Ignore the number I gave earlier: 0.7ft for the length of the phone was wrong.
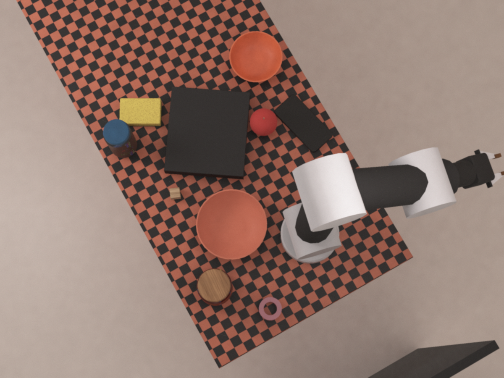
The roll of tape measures 0.2ft across.
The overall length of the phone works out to 0.5ft.
